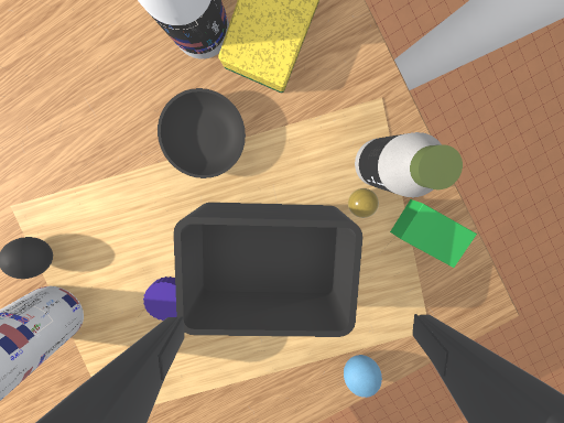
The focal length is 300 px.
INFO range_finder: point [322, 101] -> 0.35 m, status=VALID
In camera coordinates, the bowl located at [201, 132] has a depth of 0.35 m.
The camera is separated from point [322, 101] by 0.35 m.
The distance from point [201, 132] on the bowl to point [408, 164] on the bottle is 0.23 m.
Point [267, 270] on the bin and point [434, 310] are 0.24 m apart.
